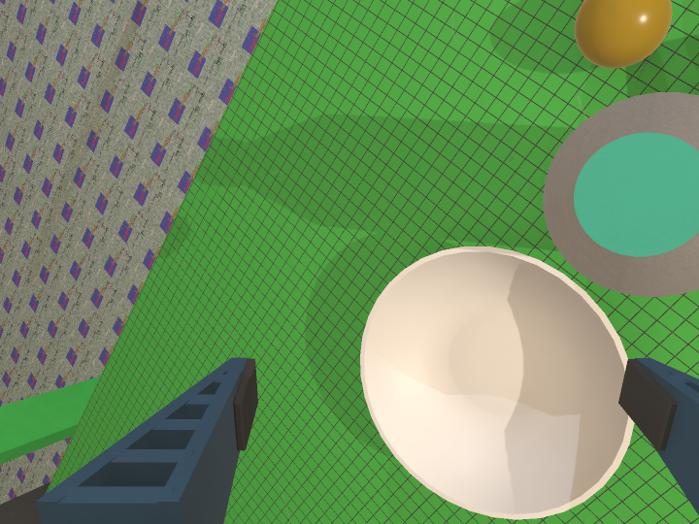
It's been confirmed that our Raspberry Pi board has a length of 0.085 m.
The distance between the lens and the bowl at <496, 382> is 0.328 m.
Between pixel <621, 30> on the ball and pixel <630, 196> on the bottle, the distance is 0.157 m.
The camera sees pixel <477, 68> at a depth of 0.319 m.
